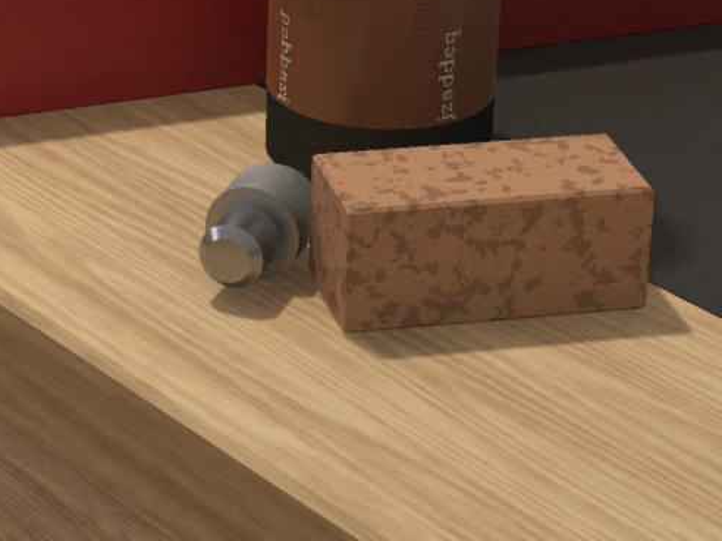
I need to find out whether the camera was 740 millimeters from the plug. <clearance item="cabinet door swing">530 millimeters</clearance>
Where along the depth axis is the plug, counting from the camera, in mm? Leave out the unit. 667
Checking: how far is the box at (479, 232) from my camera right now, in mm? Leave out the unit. 656
